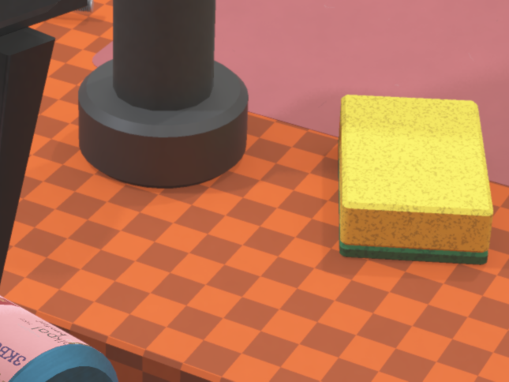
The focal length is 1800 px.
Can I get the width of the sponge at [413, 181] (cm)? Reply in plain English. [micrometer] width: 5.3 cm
Edge to edge, the sponge at [413, 181] spans 5.3 cm.
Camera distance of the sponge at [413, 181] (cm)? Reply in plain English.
The camera is separated from the sponge at [413, 181] by 64.4 cm.
